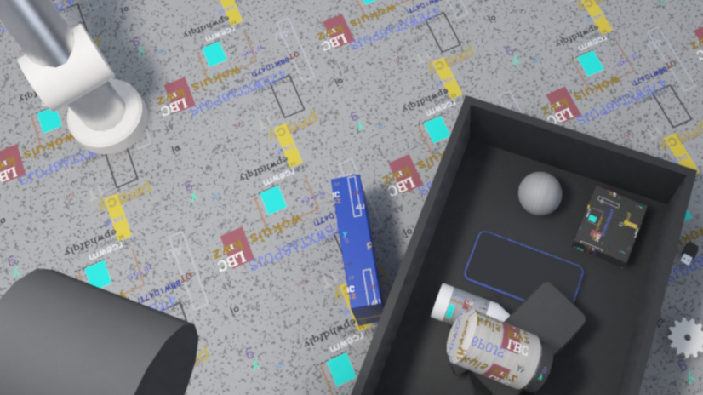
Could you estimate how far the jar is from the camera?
1058 mm
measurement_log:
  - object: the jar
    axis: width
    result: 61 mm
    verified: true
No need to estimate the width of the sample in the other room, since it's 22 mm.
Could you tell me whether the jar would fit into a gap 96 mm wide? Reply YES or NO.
YES
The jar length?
120 mm
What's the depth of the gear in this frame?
1186 mm
